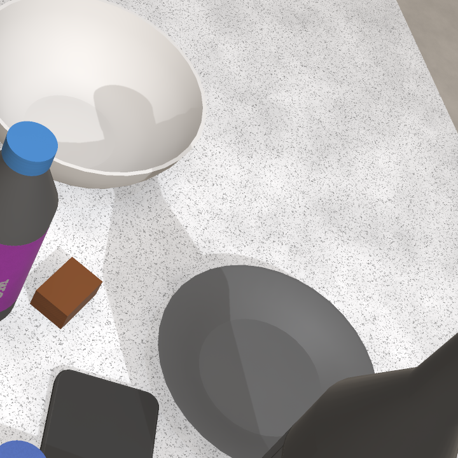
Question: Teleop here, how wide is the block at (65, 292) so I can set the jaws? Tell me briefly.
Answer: It measures about 3.1 cm.

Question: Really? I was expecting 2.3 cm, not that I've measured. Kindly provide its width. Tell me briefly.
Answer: Close to 3.1 cm.

